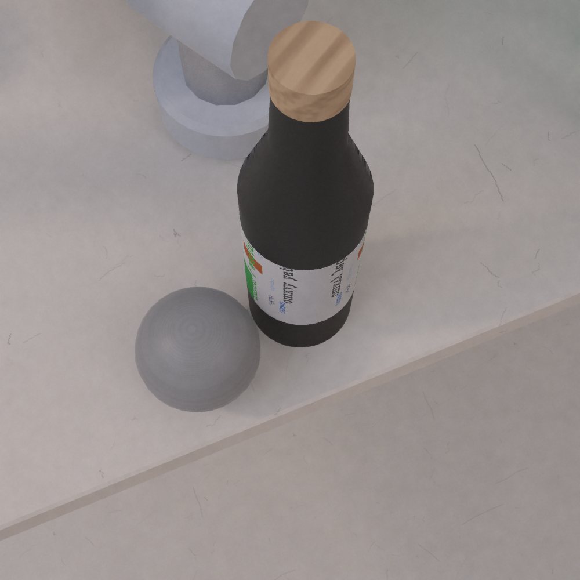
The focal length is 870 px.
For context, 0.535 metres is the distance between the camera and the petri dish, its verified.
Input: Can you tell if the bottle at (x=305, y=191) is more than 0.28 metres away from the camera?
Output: Yep.
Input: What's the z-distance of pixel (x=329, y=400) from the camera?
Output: Around 0.504 metres.
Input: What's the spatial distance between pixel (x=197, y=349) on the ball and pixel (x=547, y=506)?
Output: Around 0.928 metres.
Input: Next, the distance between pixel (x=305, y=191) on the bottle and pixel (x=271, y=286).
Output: Around 0.087 metres.
